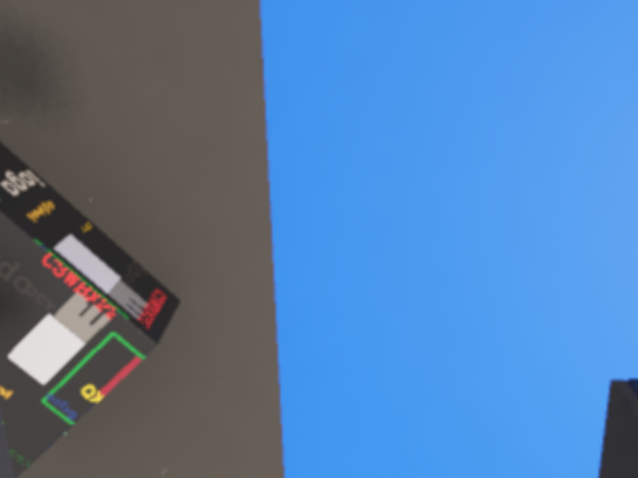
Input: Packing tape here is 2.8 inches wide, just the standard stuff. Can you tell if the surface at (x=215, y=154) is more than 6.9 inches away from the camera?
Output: yes
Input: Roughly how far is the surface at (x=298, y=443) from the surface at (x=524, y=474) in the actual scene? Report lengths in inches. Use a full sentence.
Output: In the real scene, the surface at (x=298, y=443) and the surface at (x=524, y=474) are separated by 3.8 inches, point to point.
